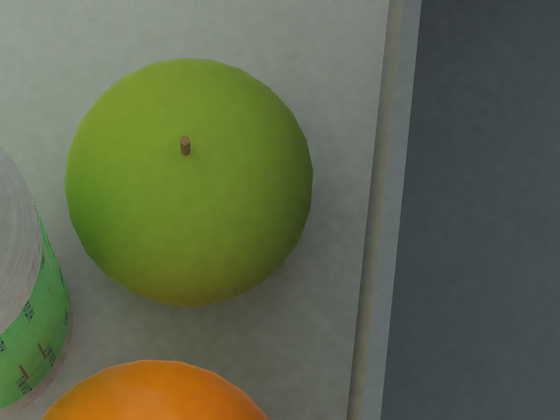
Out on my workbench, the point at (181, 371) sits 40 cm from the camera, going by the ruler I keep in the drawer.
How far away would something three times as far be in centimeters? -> That comes to 120 cm.
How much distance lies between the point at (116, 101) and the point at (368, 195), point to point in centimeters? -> Straight line: 6 cm.
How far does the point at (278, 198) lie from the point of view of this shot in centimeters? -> That's 41 cm.
